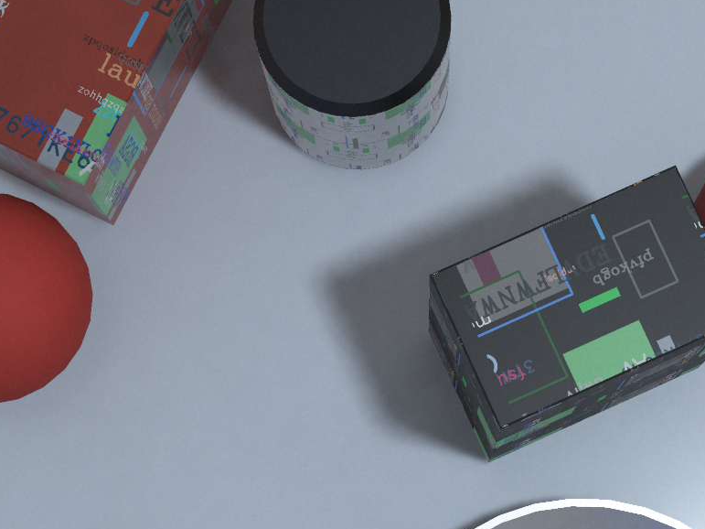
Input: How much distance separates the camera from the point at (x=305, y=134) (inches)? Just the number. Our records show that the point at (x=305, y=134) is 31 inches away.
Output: 31
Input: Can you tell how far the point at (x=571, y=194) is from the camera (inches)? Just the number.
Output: 32.3
